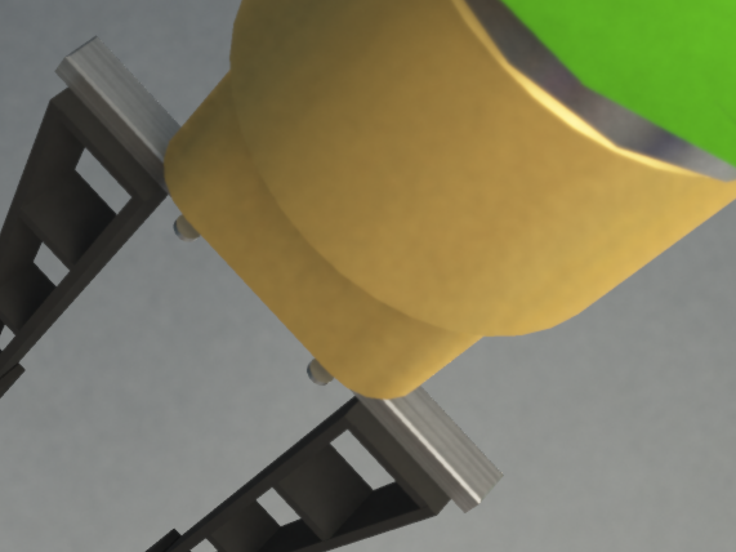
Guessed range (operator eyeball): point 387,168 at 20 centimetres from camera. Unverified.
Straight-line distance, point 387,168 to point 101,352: 34.7 centimetres.
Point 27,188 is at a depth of 35.8 centimetres.
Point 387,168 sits 26.1 centimetres from the camera.
